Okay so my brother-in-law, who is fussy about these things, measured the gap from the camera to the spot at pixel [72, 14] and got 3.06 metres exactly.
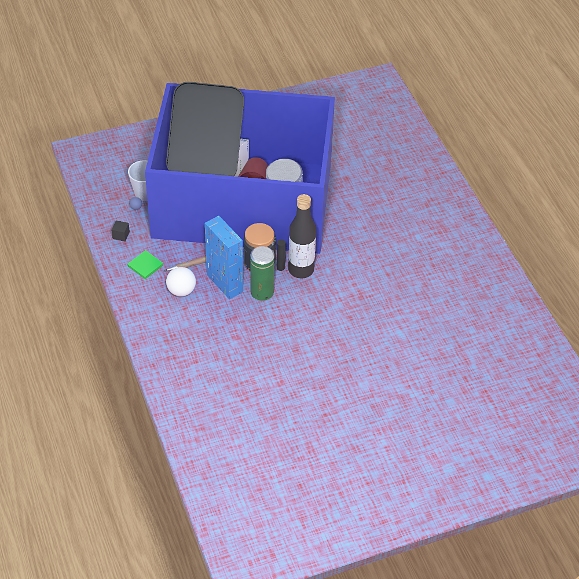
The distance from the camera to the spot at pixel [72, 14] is 3.06 metres.
